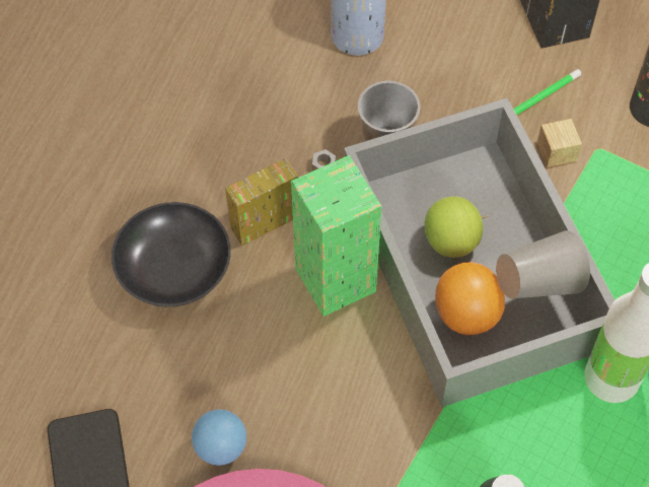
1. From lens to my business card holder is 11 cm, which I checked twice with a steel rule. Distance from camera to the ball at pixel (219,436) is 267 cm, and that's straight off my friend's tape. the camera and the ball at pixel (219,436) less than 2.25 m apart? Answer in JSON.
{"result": false}
